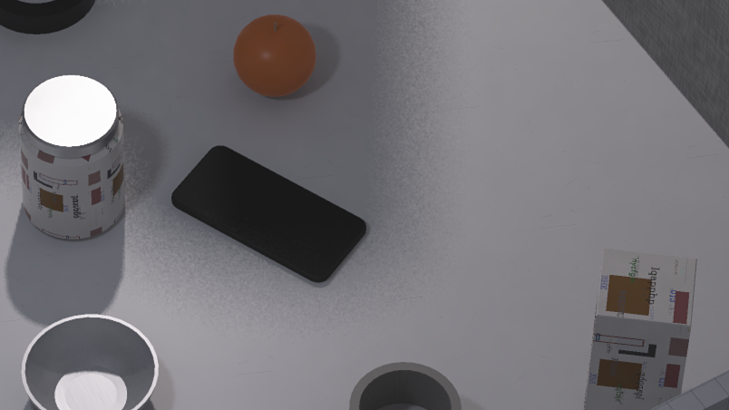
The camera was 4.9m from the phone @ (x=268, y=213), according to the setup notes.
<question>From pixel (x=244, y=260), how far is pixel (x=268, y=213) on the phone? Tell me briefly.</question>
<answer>Straight line: 0.07m.</answer>
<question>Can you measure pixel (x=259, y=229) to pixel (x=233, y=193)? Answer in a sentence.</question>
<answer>I get 0.06m.</answer>
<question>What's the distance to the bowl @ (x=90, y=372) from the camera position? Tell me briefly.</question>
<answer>4.76m from the camera.</answer>
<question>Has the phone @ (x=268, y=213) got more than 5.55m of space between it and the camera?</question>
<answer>Nope.</answer>
